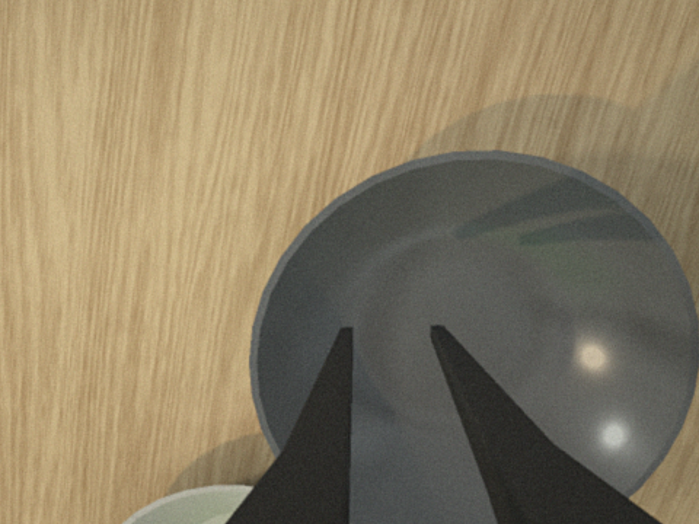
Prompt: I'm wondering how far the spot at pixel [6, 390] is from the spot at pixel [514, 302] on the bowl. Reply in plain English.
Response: The distance from the spot at pixel [514, 302] on the bowl to the spot at pixel [6, 390] is 10 in.

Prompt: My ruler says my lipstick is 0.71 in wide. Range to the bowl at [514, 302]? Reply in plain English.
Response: The distance between the lens and the bowl at [514, 302] is 7 in.

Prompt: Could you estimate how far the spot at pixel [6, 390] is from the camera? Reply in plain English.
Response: The depth of the spot at pixel [6, 390] is 8.2 in.

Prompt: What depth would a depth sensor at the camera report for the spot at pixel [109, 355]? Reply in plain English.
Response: The range from the camera to the spot at pixel [109, 355] is 7.9 in.

